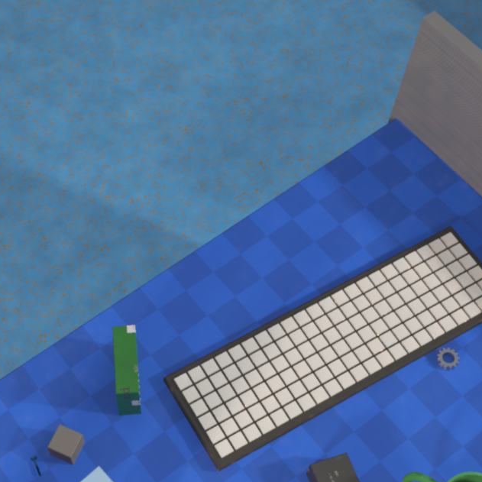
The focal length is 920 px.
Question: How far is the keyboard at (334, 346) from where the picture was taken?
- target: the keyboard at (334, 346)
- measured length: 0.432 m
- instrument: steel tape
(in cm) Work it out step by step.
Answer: Actual size: about 43.2 cm (as stated)
Edge pixels: (190, 425), (480, 261)
Size in the image = sqrt((480 - 190)^2 + (425 - 261)^2) = 333 px
Distance = focal length * actual size / size in the image = 920 * 43.2 / 333 = 119.4 cm
